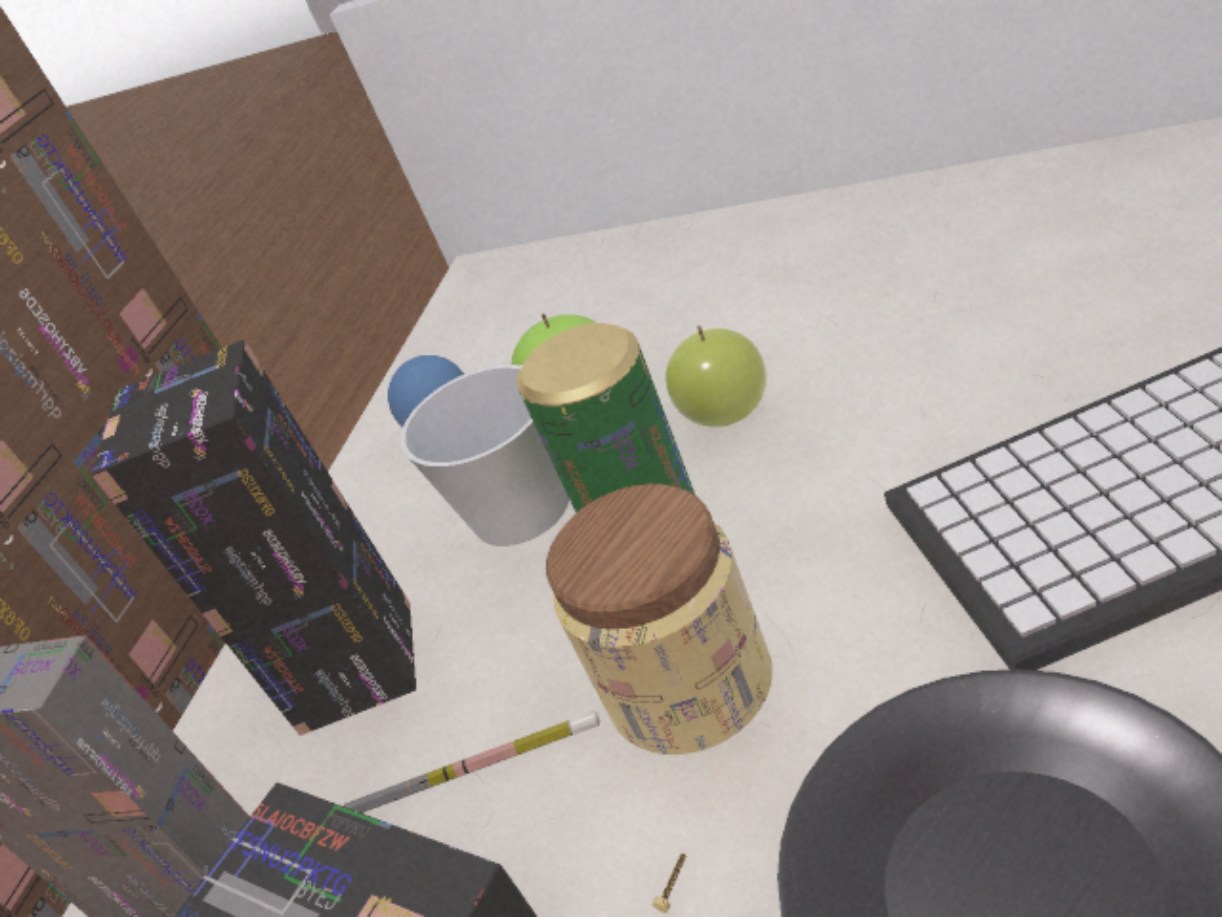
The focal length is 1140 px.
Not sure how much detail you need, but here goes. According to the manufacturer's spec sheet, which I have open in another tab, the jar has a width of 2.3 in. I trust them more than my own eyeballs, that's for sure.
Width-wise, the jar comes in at 2.3 in.
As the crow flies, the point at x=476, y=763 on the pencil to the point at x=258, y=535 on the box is 4.5 in.
